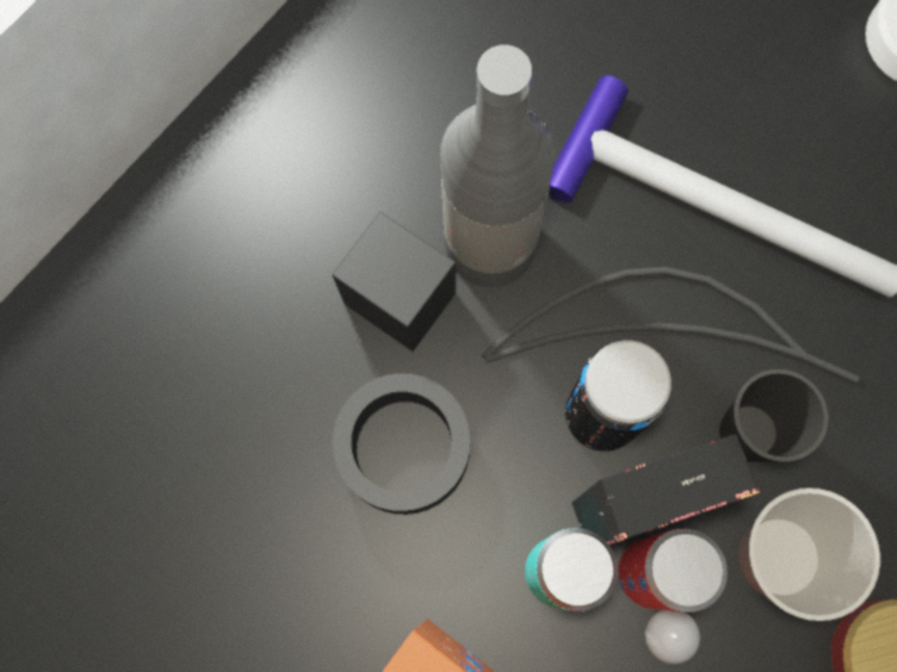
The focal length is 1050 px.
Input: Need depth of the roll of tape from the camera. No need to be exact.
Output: 32 in
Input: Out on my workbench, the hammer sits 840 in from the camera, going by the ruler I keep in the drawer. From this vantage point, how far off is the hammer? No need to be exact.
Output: 840 in can't be right. It looks like about 34 in.
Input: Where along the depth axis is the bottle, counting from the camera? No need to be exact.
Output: 26 in
